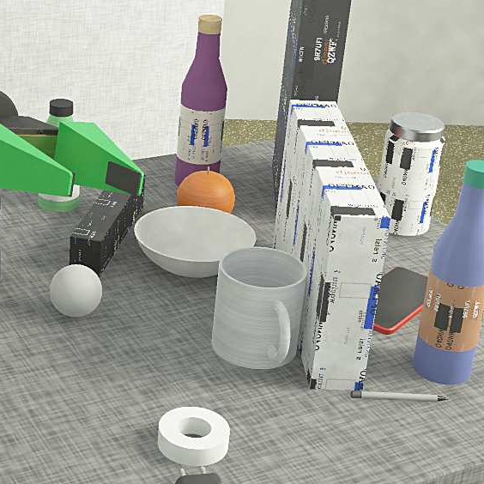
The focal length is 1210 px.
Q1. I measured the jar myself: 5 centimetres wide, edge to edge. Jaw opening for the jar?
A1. 5 centimetres

